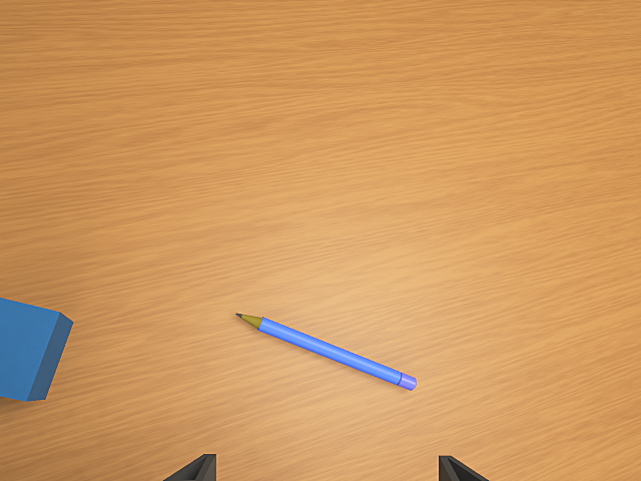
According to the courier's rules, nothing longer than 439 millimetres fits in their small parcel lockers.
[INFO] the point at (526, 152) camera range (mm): 360
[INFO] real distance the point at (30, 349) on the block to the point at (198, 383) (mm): 80
